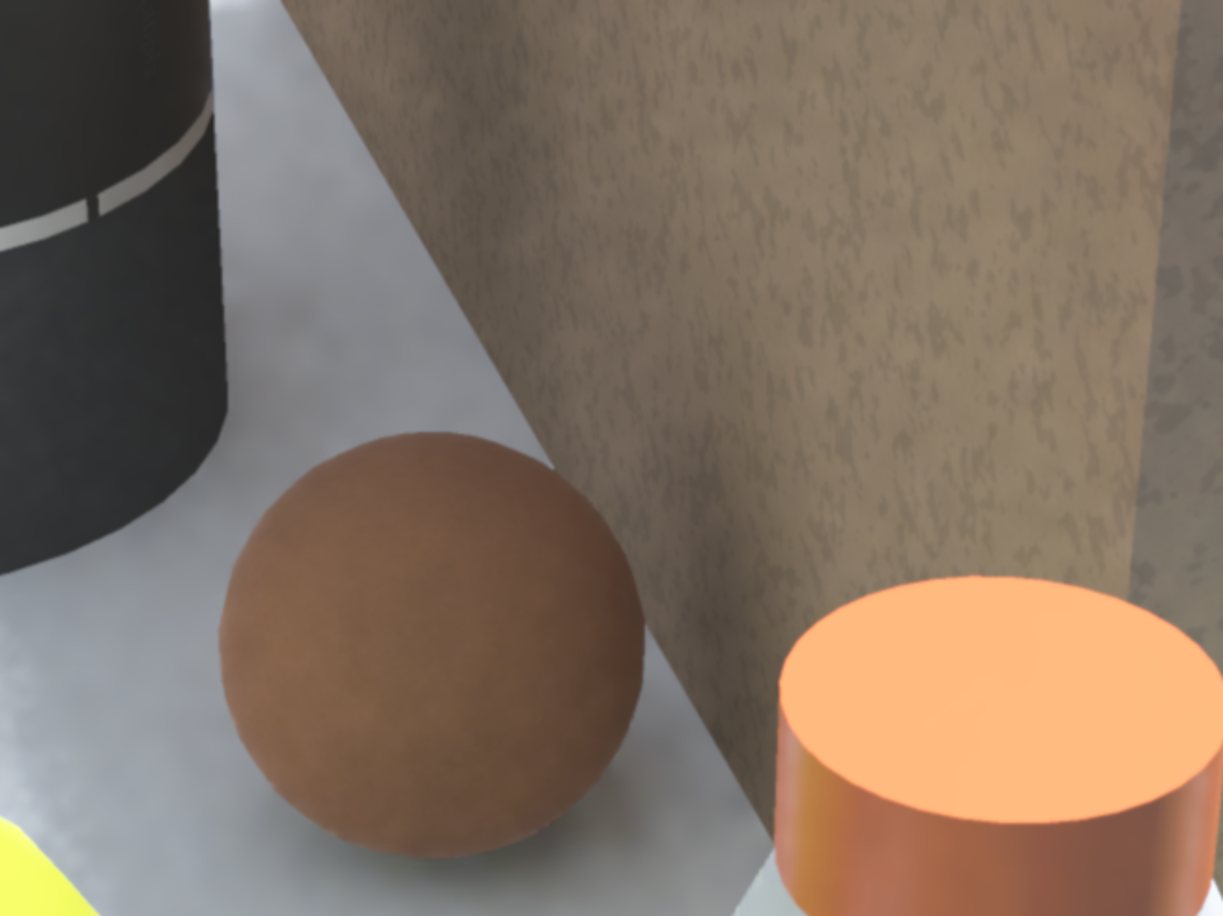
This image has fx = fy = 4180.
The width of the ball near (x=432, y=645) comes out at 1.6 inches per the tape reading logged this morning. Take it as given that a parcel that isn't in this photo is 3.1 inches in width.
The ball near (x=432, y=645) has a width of 1.6 inches.
